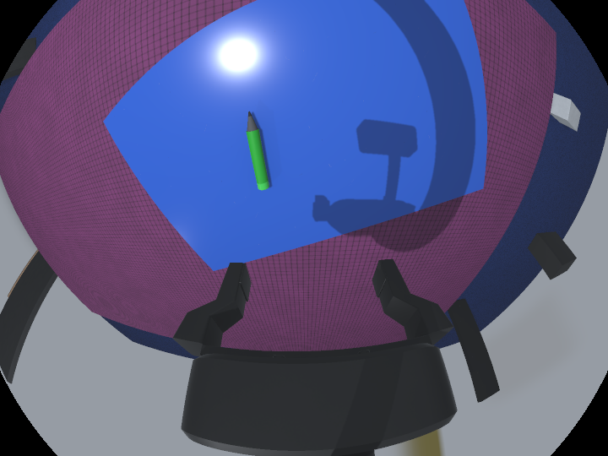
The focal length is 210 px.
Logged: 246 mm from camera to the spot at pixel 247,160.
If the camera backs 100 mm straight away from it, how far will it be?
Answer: Going by the figure you gave, it's 346 mm.
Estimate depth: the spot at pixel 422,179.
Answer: 262 mm.
